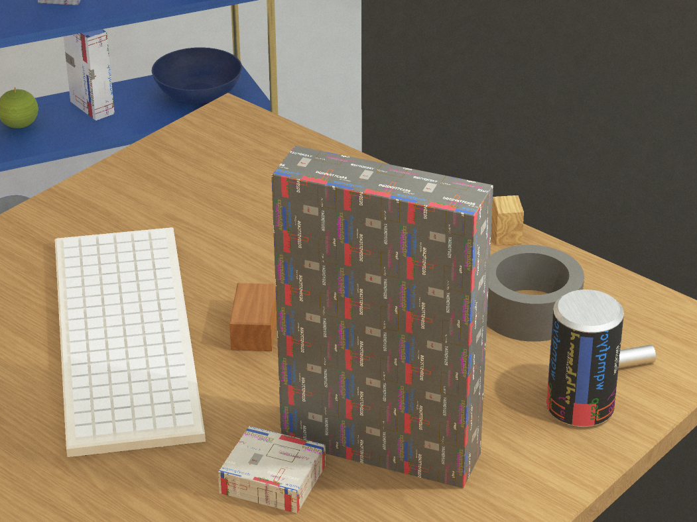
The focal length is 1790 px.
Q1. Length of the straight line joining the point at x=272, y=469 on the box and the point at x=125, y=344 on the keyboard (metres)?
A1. 0.26 metres

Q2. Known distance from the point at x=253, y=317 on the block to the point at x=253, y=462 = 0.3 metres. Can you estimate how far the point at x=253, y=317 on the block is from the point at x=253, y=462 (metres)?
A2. 0.3 metres

